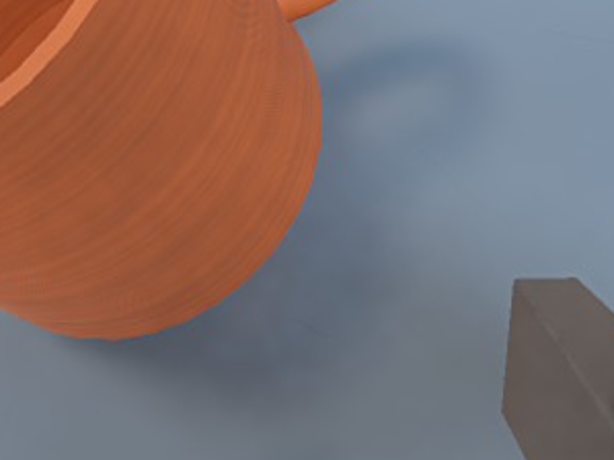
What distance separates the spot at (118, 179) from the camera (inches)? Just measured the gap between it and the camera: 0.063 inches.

Roughly 5.9 inches. The 0.063 inches figure must have the wrong number or unit.

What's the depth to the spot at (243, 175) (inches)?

6.9 inches.

